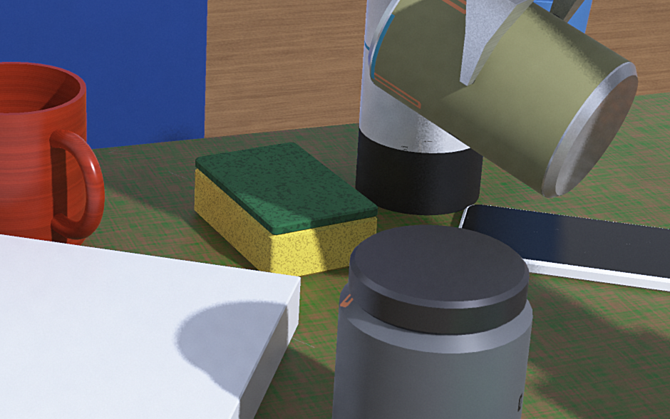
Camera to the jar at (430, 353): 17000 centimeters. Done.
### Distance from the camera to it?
Roughly 64.3 centimeters. The 17000 centimeters figure must have the wrong number or unit.

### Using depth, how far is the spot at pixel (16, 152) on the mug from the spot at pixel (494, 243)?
29.4 centimeters

